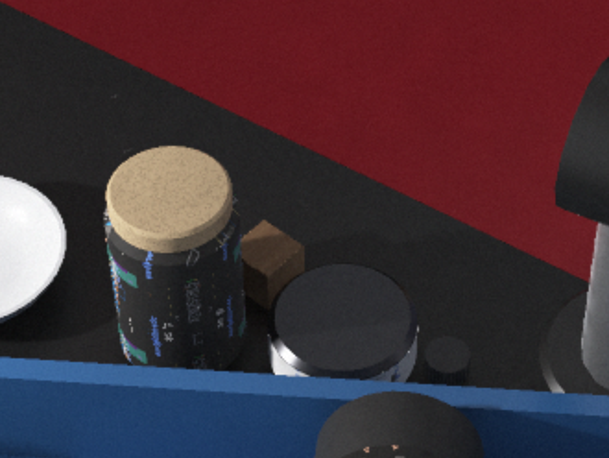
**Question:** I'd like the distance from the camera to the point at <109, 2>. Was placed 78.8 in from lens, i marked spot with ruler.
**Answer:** 78.8 in

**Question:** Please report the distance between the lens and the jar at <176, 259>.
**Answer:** 30 in

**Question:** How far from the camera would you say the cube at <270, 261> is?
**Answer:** 33 in

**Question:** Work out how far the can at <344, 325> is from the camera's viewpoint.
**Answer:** 32 in

